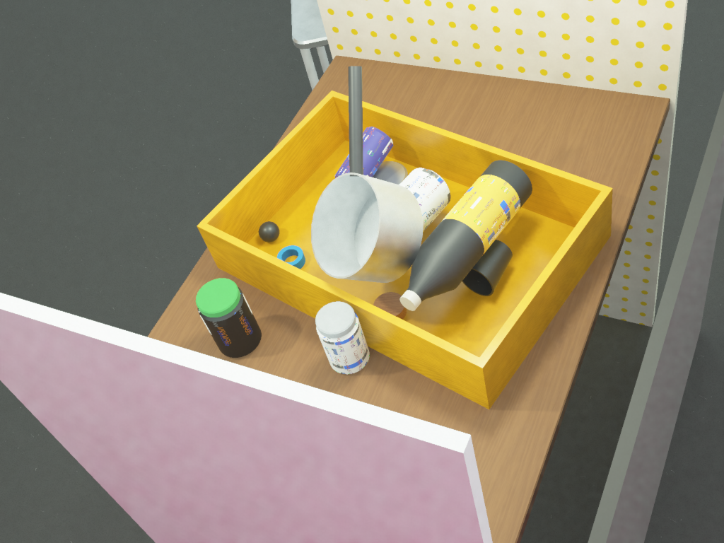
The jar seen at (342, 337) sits 1.4 meters from the camera.
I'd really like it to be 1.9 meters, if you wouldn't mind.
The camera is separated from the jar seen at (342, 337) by 1.4 meters.
